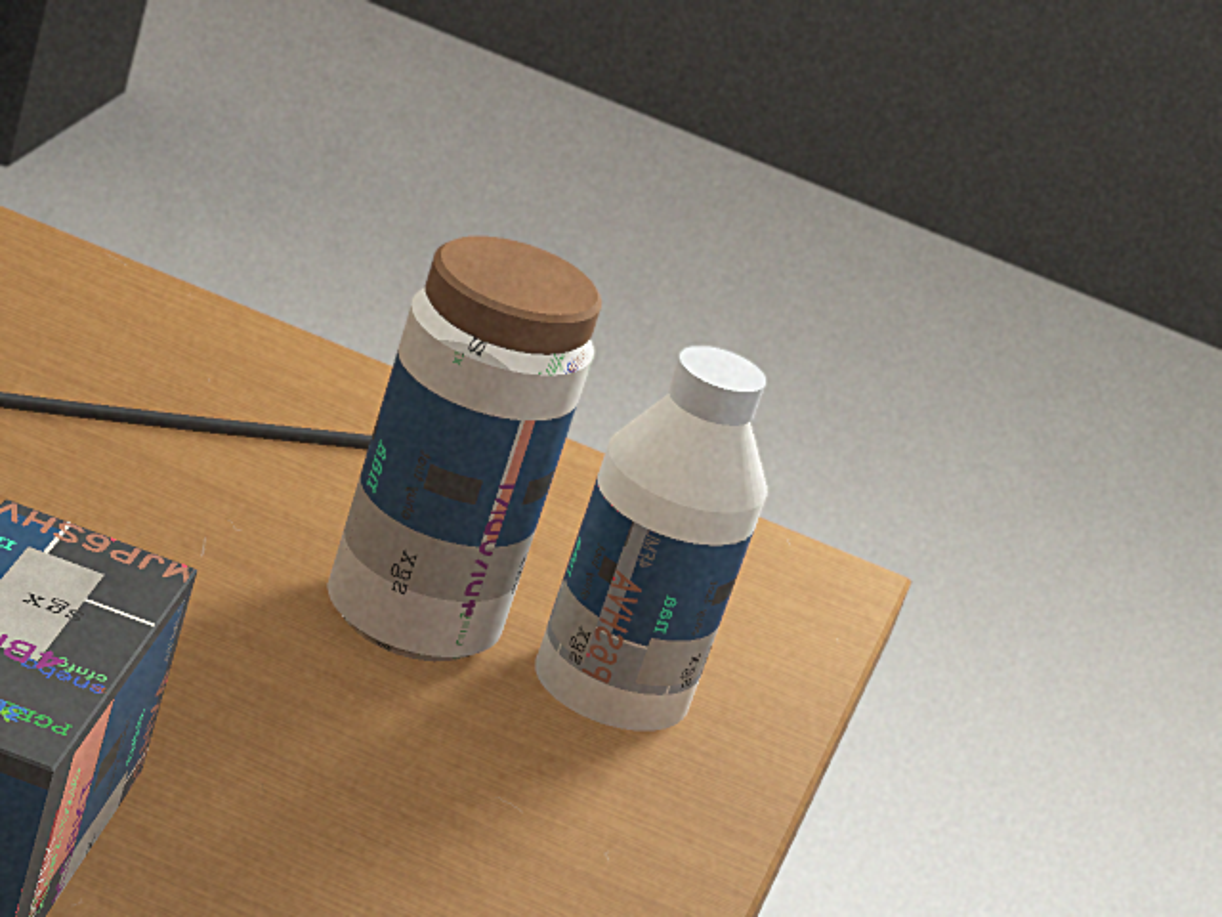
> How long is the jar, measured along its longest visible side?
14.5 cm
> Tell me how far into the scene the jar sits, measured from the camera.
104.8 cm
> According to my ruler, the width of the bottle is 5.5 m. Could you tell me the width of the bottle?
5.5 m can't be right. It looks like about 5.5 cm.
